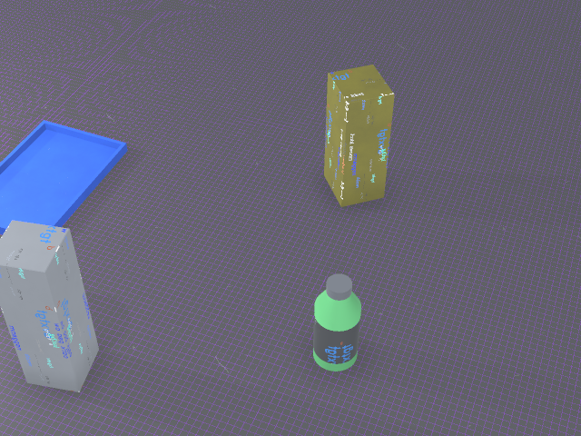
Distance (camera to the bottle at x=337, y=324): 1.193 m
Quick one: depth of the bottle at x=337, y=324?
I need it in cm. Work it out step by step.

Distance from the camera ≈ 119.3 cm (given)
Answer: 119.3 cm
